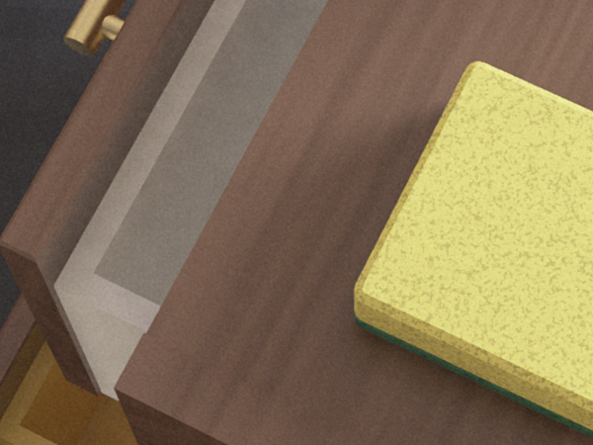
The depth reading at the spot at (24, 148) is 115.4 centimeters.
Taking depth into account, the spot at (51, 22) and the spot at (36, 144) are 6.7 centimeters apart.
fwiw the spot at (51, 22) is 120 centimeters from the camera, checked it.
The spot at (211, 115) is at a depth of 69.6 centimeters.
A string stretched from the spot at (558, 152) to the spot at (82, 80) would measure 64.2 centimeters.
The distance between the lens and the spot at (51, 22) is 120 centimeters.
